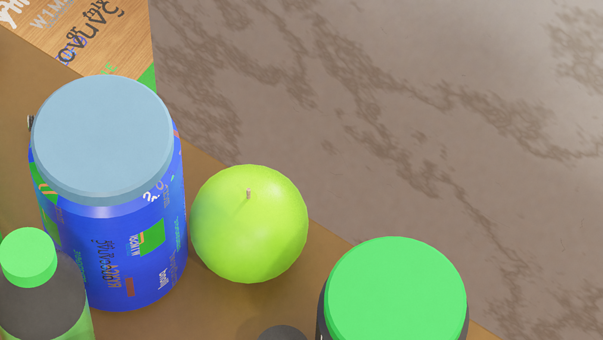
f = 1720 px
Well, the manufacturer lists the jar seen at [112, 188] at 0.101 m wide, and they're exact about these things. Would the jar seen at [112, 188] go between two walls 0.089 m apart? No.
